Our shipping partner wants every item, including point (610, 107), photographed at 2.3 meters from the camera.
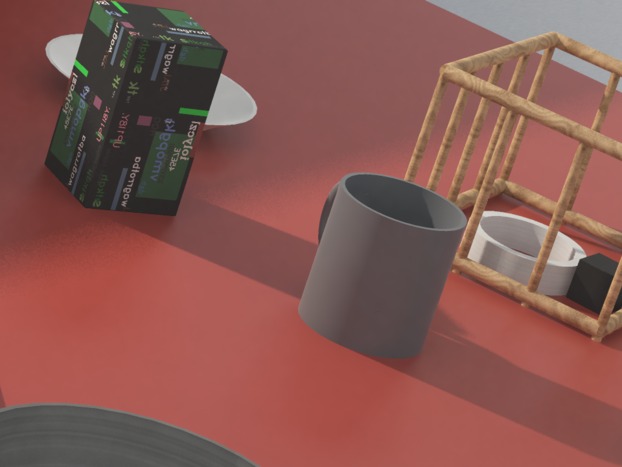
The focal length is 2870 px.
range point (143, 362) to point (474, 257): 0.4 meters
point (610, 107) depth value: 2.6 meters
